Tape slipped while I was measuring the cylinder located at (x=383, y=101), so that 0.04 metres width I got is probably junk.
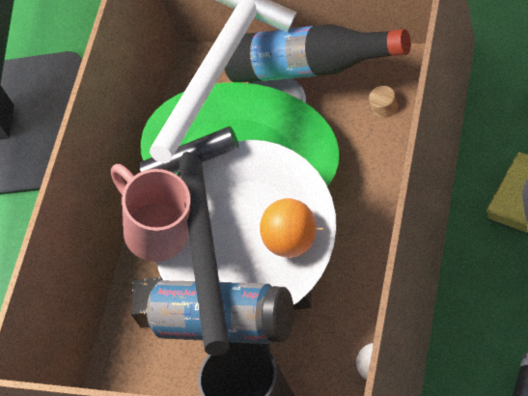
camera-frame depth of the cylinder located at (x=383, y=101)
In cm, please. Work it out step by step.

Real size ~ 3.0 cm
Edges: (370, 105), (395, 98)
Size in the image = sqrt((395 - 370)**2 + (105 - 98)**2) = 26 px
Focal length ~ 1340 px
Distance from the camera = focal length * real size / size in the image = 1340 * 3.0 / 26 = 154.6 cm
